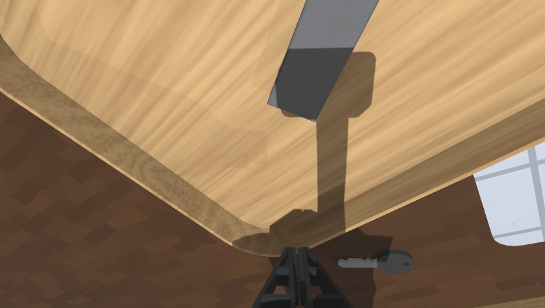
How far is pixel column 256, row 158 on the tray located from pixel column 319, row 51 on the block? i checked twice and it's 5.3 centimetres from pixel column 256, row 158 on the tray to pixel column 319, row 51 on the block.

5.3 centimetres

